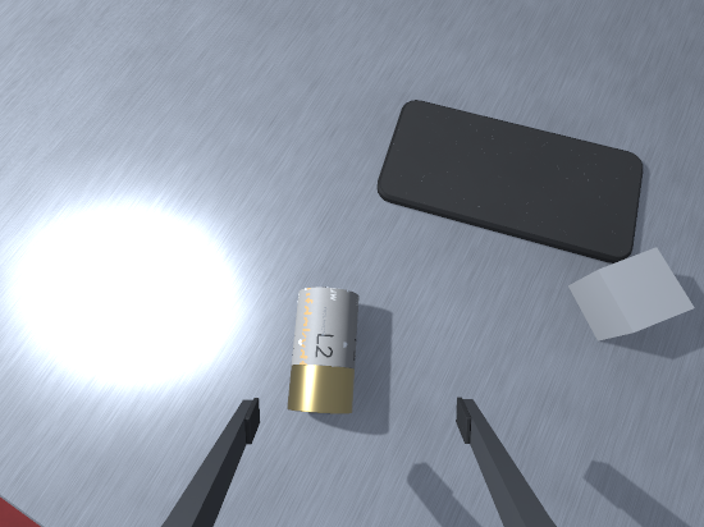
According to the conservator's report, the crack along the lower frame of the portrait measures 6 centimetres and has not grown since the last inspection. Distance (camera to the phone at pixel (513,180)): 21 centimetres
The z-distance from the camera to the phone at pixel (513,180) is 21 centimetres.
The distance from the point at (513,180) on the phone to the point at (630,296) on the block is 7 centimetres.
